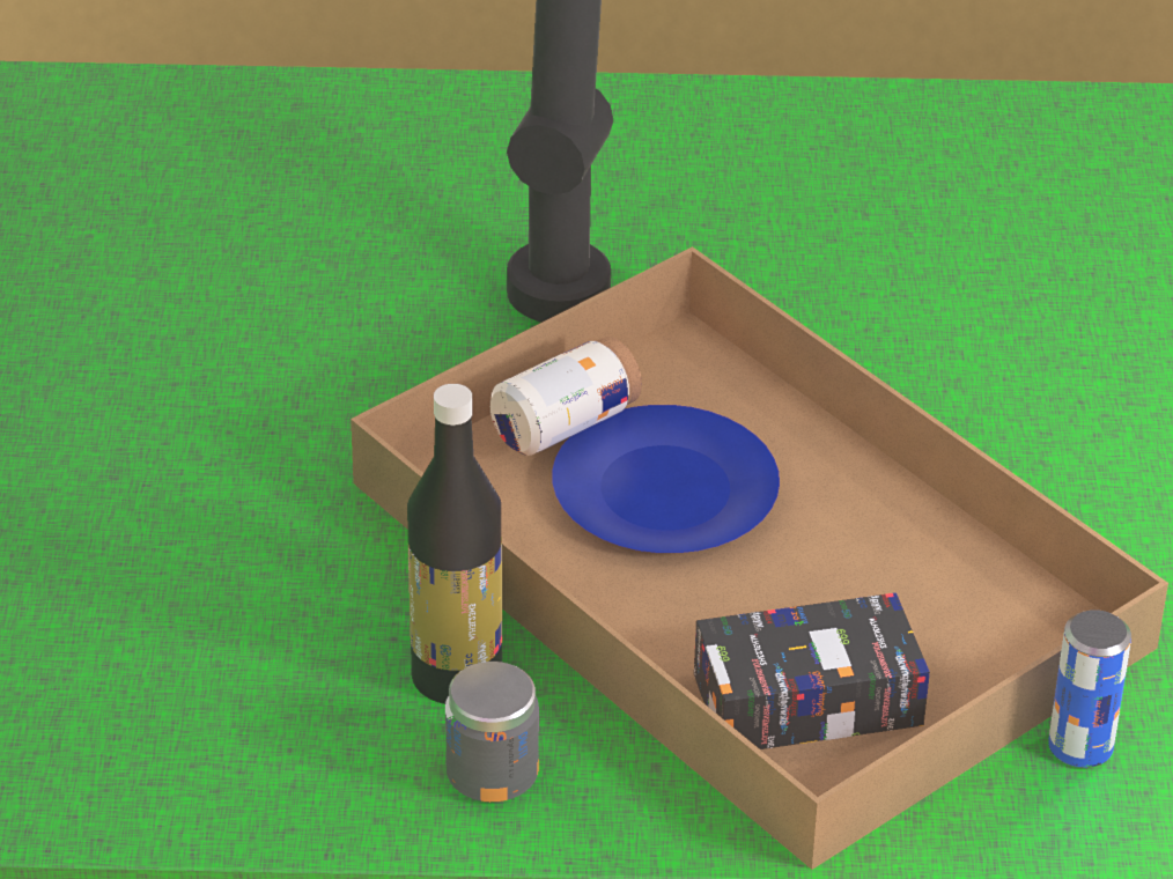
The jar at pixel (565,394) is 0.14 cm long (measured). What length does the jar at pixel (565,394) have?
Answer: I think there's been a mix-up: it looks like 0.14 metres, not 0.14 cm.
